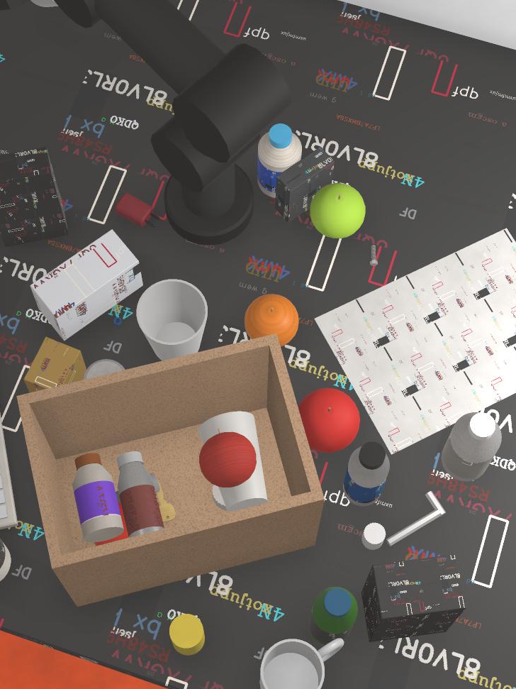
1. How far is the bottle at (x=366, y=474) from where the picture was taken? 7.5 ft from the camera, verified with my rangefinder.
7.5 ft
